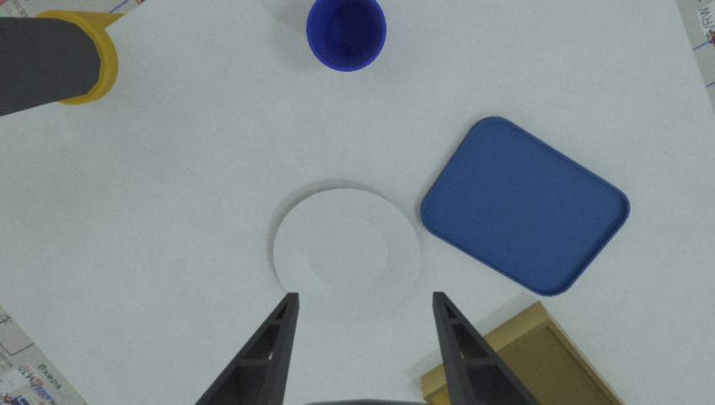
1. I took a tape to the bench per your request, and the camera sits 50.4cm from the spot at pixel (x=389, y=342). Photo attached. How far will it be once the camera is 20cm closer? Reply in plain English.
It works out to 30.4cm.
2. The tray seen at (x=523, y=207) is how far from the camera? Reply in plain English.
The depth of the tray seen at (x=523, y=207) is 44.7cm.
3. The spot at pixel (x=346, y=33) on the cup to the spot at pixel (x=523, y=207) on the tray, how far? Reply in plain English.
Going straight from the spot at pixel (x=346, y=33) on the cup to the spot at pixel (x=523, y=207) on the tray covers 21.7cm.
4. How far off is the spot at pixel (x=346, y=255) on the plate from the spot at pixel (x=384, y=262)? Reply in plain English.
Going straight from the spot at pixel (x=346, y=255) on the plate to the spot at pixel (x=384, y=262) covers 3.7cm.
